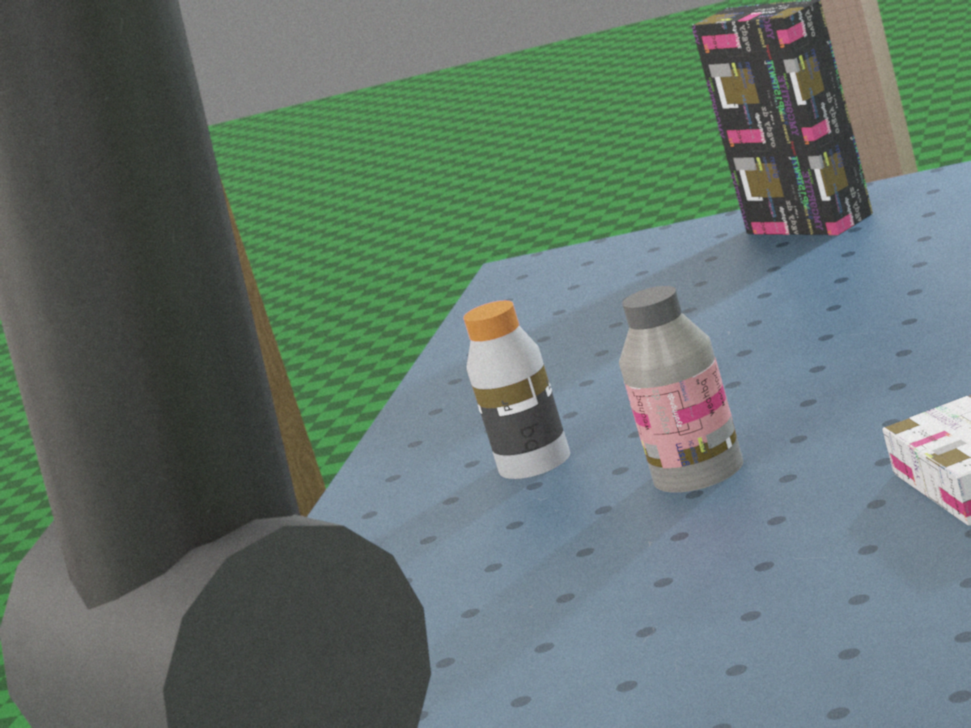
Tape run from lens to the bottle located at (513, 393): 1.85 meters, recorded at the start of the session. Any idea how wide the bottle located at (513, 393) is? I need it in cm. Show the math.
Distance = 185.0 cm (your figure)
Edges: (477, 399), (547, 378)
Apparent size = √((547 − 477)² + (399 − 378)²) = 73 px
Focal length ≈ 2280 px
Physical size = distance × apparent size / focal length = 185.0 × 73 / 2280 = 5.9 cm
